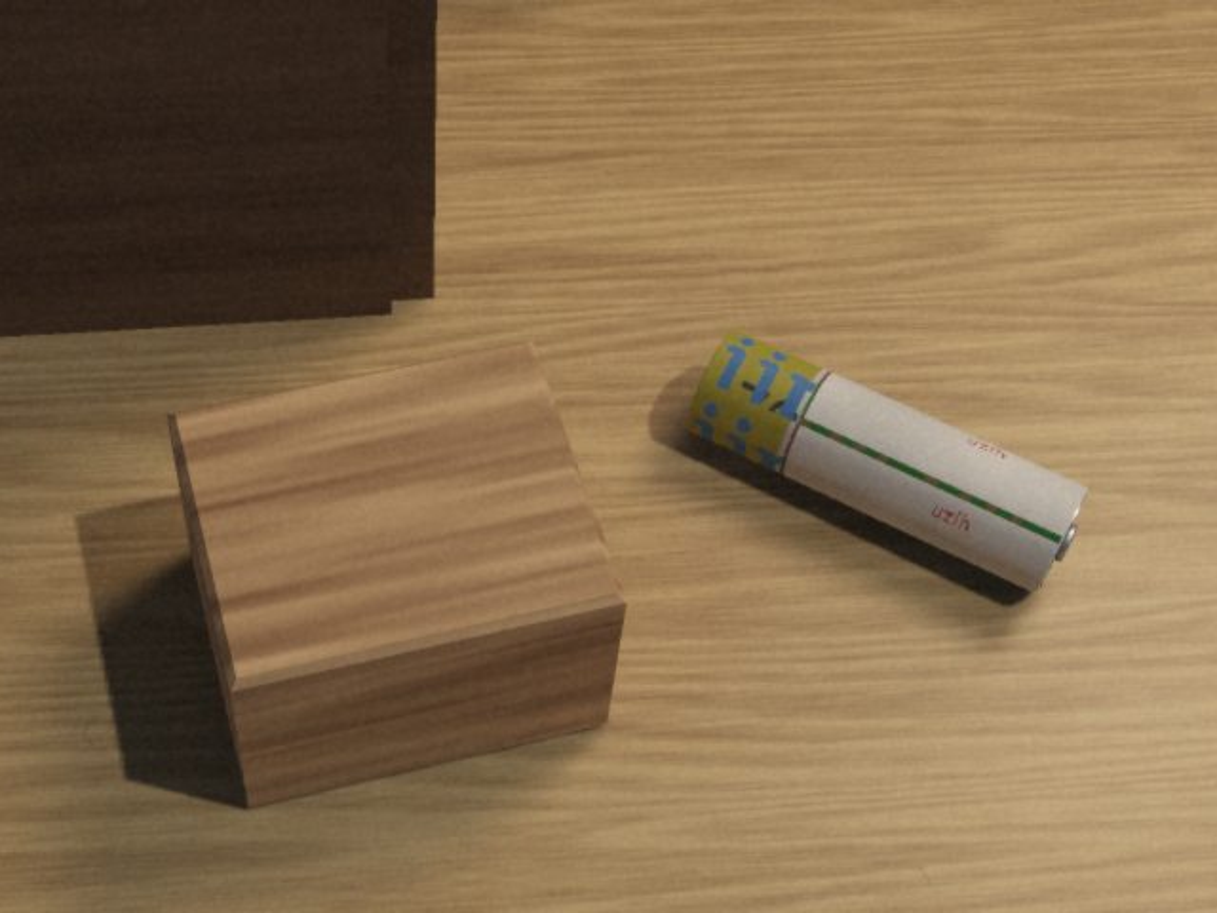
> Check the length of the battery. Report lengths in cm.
7.1 cm
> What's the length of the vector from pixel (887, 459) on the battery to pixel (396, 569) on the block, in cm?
9.8 cm
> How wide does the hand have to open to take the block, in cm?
6.3 cm
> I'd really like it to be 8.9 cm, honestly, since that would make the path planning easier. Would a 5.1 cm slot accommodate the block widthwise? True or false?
False
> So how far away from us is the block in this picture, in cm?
32.5 cm
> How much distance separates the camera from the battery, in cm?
36.9 cm
